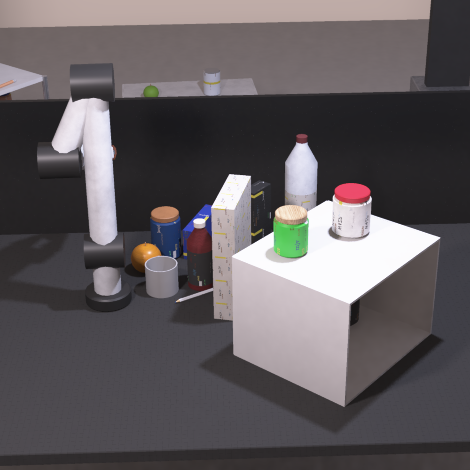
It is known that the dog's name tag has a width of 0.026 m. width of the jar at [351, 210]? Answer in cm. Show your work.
Distance from the camera ≈ 225.2 cm
Endpoints: (332, 210), (370, 211)
Span in pixels = √((370 - 332)² + (211 - 210)²) = 38 px
Focal length ≈ 990 px
True span = distance from the camera × span in pixels / focal length = 225.2 × 38 / 990 = 8.6 cm
